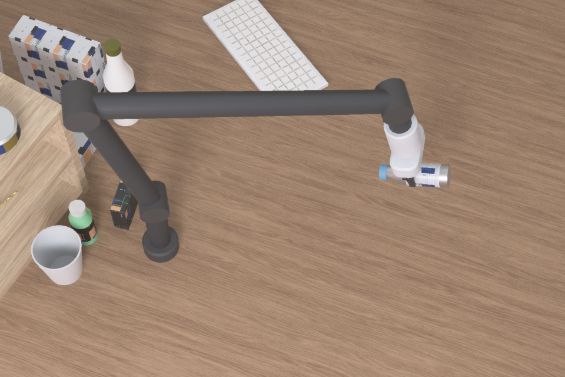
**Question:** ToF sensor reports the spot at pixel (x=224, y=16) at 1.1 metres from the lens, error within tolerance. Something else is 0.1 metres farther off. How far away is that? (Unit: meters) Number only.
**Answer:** 1.2

